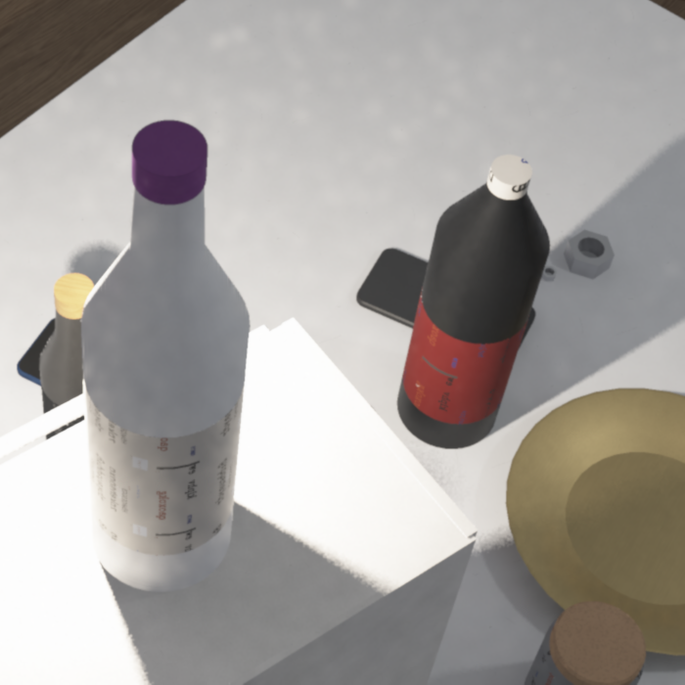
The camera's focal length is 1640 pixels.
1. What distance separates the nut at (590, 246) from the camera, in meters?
1.549 m
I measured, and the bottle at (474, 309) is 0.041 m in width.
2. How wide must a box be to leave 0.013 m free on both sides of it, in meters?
0.067 m
